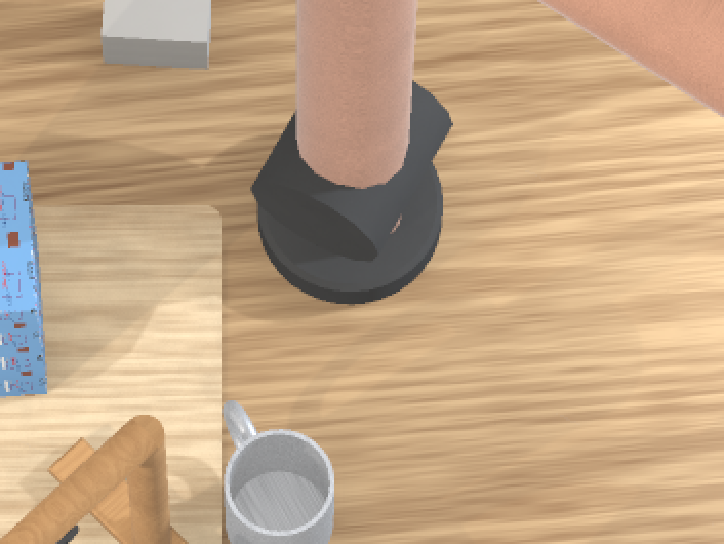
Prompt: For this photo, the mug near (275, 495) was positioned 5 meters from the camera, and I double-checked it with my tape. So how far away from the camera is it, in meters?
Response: It's 5 meters, as stated.

